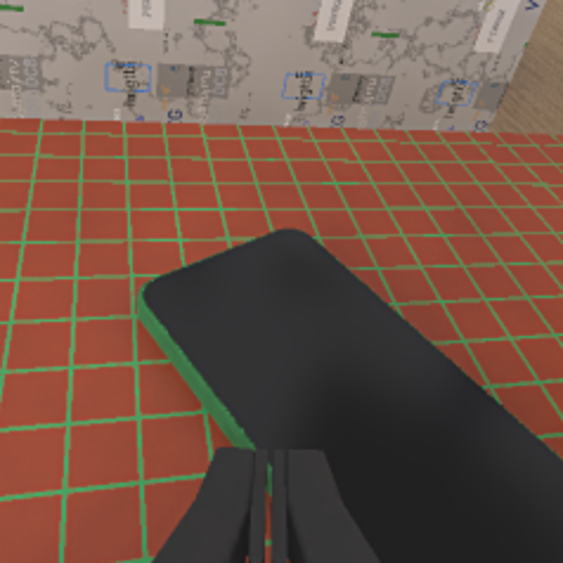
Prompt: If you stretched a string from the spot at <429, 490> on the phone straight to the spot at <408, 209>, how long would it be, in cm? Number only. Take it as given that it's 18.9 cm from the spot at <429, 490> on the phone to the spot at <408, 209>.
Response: 18.9

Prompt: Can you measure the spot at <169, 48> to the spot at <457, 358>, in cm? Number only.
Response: 70.2

